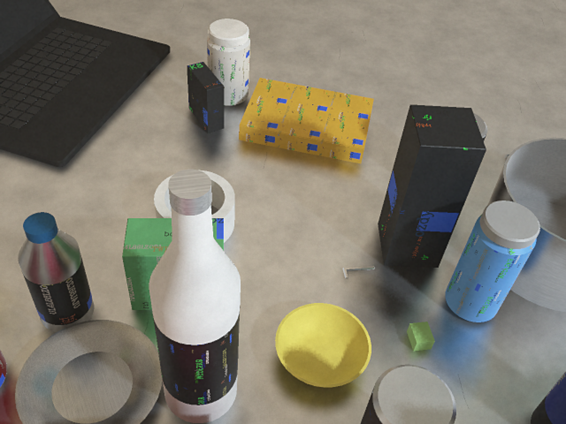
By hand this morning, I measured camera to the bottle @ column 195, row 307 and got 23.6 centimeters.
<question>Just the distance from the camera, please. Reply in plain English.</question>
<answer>Using the given value, 23.6 centimeters.</answer>
